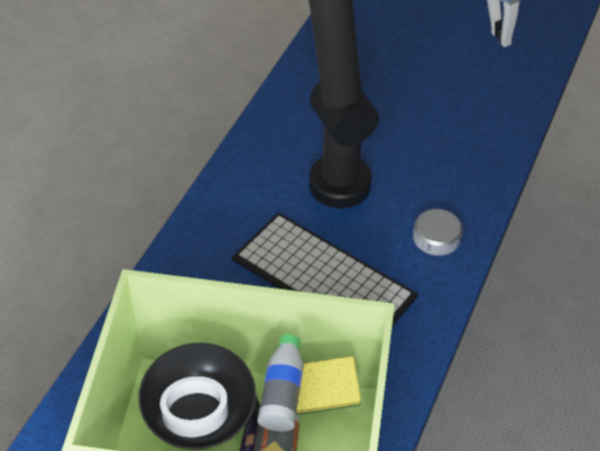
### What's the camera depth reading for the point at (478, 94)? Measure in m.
2.16

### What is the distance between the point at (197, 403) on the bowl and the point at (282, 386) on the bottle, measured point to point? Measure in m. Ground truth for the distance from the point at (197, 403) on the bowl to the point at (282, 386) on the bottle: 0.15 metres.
0.15

